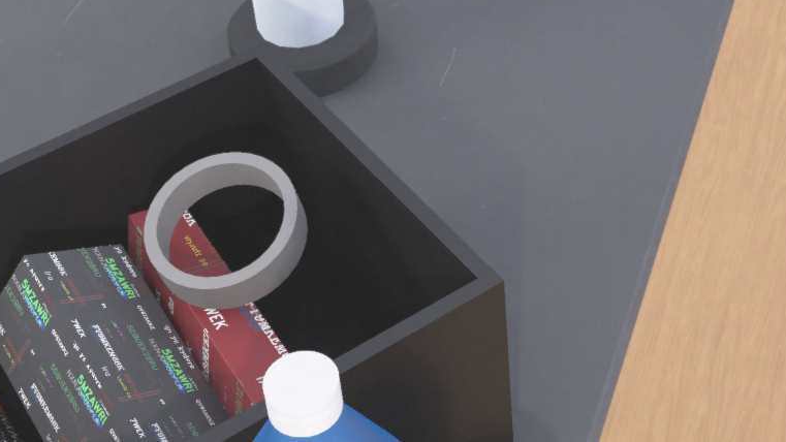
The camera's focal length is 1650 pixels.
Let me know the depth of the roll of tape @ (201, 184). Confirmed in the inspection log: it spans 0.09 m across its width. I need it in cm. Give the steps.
Actual size ≈ 9.0 cm (your figure)
Edges: (153, 266), (297, 195)
Size in the image = √((297 − 153)² + (266 − 195)²) = 161 px
Distance = focal length × actual size / size in the image = 1650 × 9.0 / 161 = 92.2 cm
